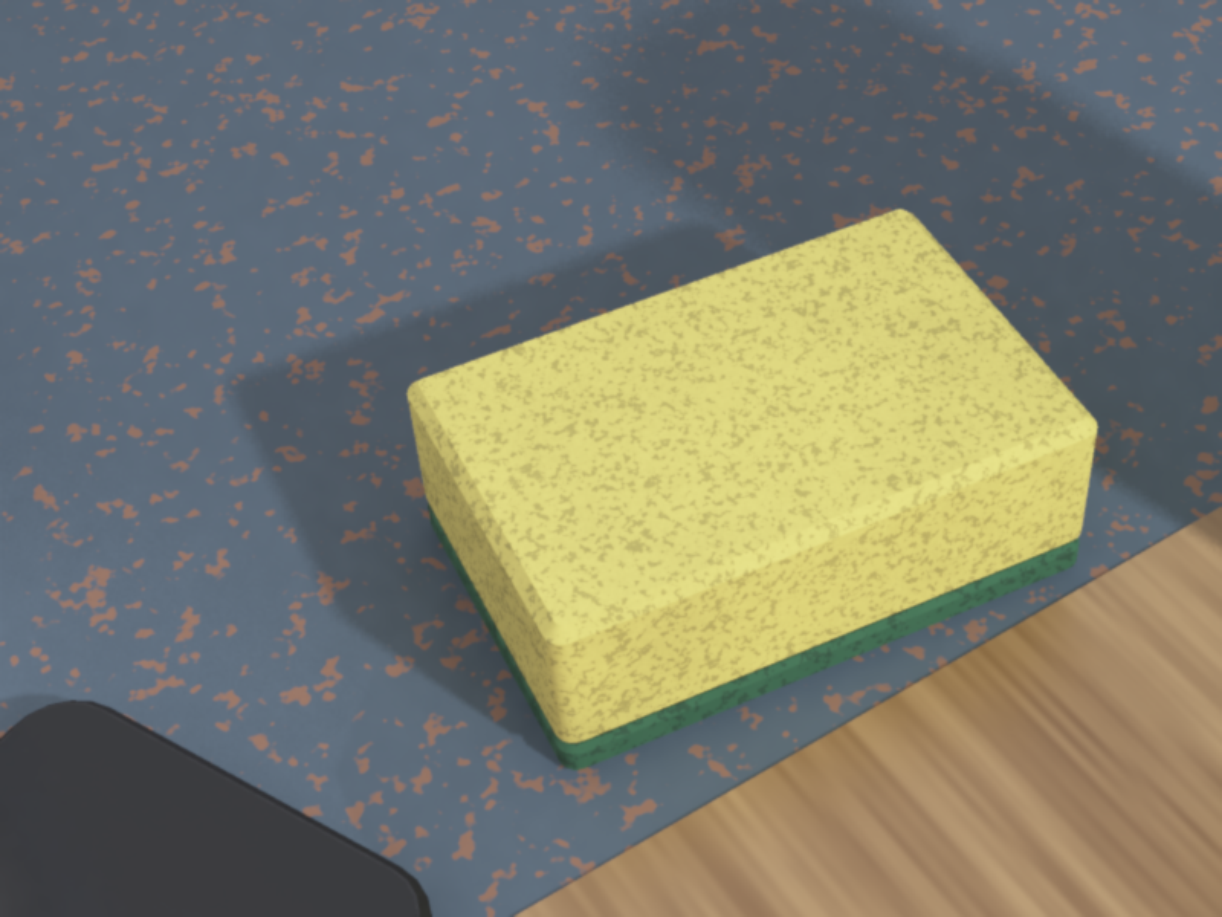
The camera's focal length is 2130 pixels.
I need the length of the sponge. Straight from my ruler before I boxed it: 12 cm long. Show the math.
Real span: about 12.0 cm (given)
So the length is 12.0 cm.
